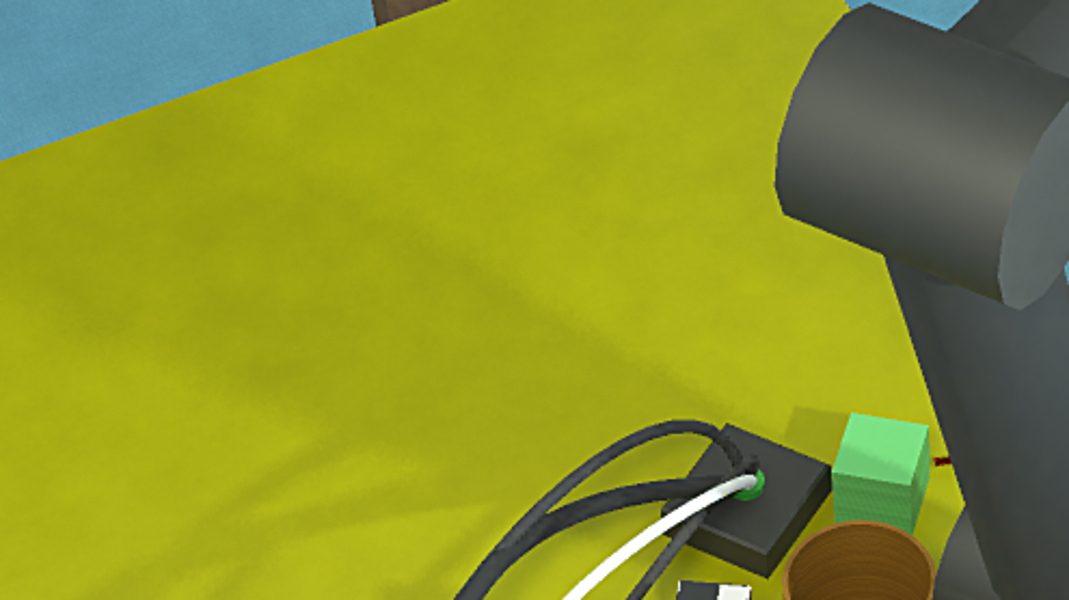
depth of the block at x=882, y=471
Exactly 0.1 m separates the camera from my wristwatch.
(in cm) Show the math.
Physical span: about 5.7 cm
Endpoints: (833, 464), (927, 481)
Span in the image = sqrt((927 - 833)^2 + (481 - 464)^2) = 96 px
Focal length: about 3680 px
Depth = focal length * physical span / span in the image = 3680 * 5.7 / 96 = 218.5 cm
